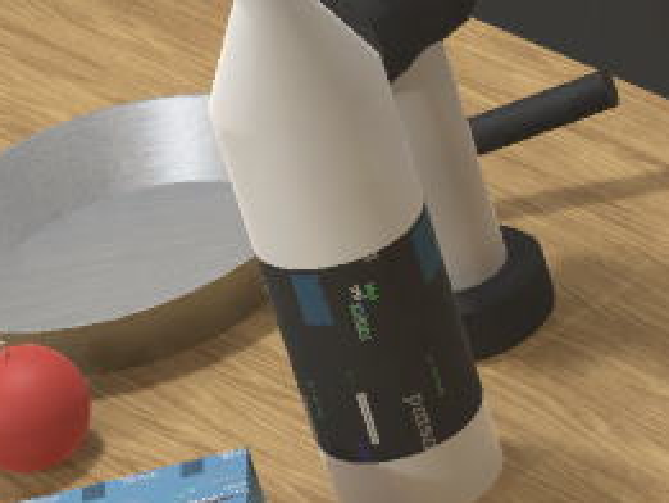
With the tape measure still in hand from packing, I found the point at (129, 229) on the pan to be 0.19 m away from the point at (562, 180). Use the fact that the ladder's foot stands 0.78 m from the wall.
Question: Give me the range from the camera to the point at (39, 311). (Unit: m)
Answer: 2.45

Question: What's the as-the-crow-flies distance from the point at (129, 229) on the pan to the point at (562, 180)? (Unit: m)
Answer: 0.19

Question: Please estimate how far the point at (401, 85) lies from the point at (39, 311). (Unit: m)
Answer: 0.24

